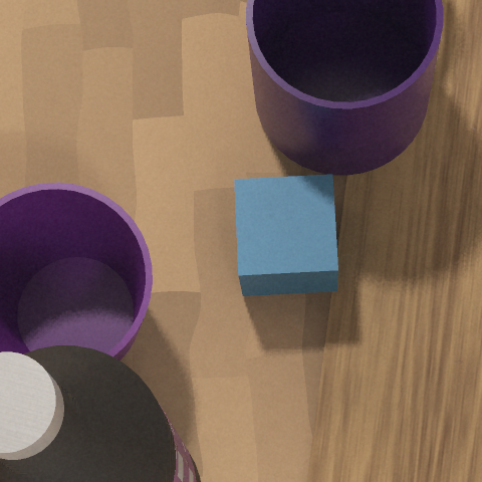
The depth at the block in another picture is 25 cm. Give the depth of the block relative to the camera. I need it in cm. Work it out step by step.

Physical size ≈ 4.4 cm
Edge pixels: (237, 237), (335, 232)
Apparent size = √((335 − 237)² + (237 − 232)²) = 98 px
Focal length ≈ 1720 px
Distance = focal length × physical size / apparent size = 1720 × 4.4 / 98 = 77.2 cm
